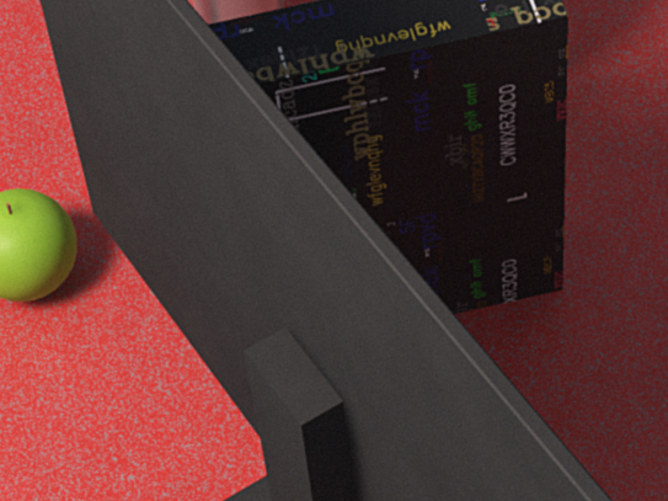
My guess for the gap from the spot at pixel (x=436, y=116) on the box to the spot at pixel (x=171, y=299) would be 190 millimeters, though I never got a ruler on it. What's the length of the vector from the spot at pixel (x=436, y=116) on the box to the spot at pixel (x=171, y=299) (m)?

about 0.201m

